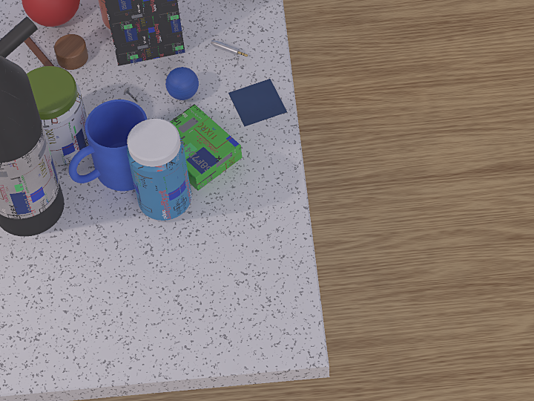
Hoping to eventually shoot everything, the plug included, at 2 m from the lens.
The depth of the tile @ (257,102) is 1.8 m.
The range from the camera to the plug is 1.8 m.
